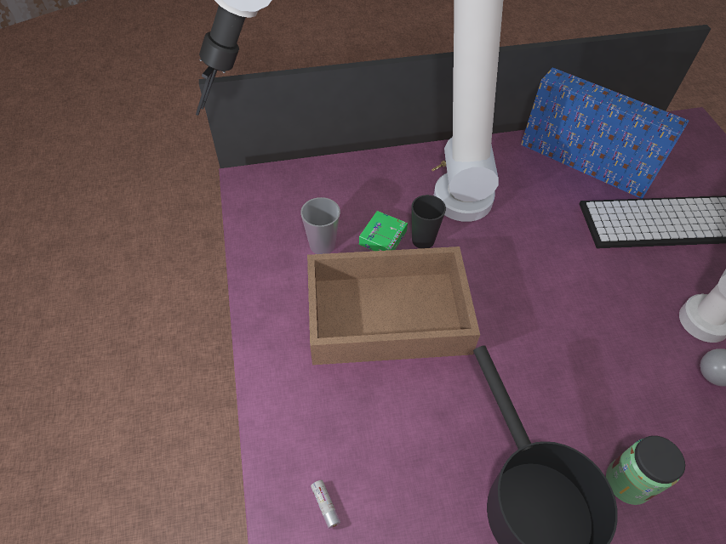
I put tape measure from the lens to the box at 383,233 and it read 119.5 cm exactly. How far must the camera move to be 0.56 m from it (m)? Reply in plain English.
Going by the figure you gave, it's 0.635 m.

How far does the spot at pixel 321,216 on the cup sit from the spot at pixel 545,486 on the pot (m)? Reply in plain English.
In the real scene, the spot at pixel 545,486 on the pot and the spot at pixel 321,216 on the cup are separated by 0.657 m, point to point.

